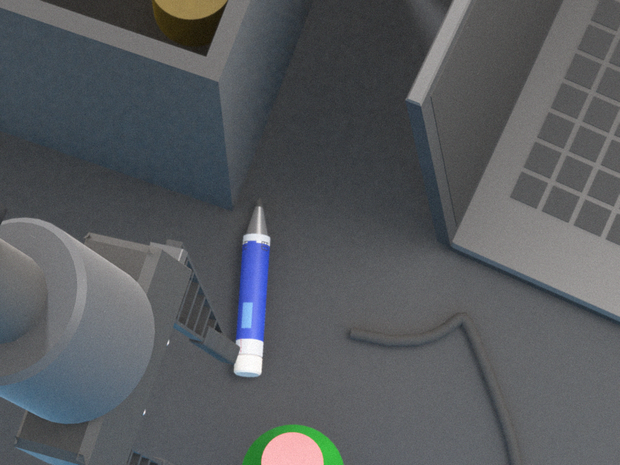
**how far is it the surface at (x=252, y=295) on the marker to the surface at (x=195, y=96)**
18.1 cm

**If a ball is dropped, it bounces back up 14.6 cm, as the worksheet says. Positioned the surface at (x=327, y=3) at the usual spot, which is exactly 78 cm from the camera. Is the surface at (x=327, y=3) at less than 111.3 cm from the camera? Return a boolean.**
true

